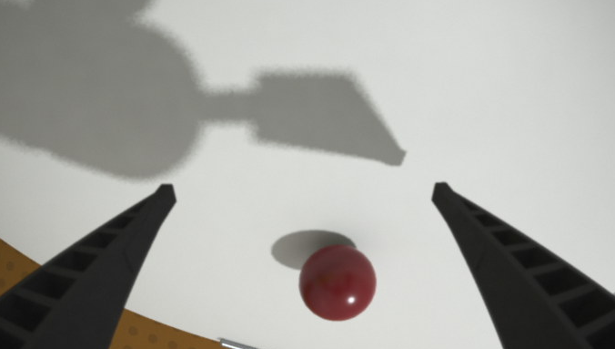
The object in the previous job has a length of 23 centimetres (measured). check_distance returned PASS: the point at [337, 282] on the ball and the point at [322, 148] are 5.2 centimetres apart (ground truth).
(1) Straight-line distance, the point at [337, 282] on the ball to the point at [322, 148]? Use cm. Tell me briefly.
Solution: Based on your figure, 5.2 centimetres.
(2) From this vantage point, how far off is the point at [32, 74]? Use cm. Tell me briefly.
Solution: 7.7 centimetres.
